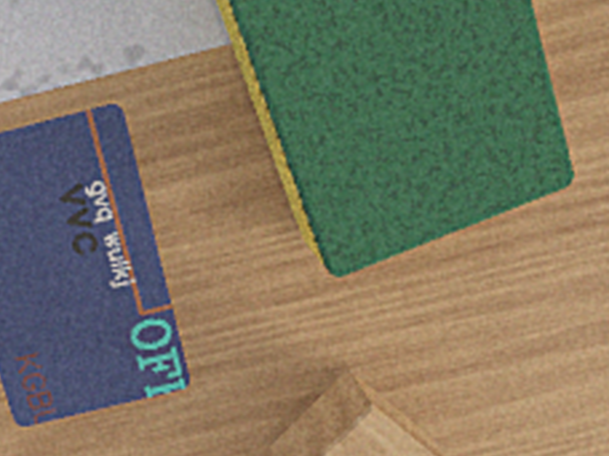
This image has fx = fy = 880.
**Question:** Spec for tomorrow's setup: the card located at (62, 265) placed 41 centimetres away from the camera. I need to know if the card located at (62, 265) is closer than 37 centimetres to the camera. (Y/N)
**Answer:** Y.

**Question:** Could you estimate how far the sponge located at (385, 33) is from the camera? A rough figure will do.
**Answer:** ~21 centimetres.

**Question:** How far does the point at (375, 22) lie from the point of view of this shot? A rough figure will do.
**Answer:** ~21 centimetres.

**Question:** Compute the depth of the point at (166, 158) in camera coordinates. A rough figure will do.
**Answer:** ~24 centimetres.

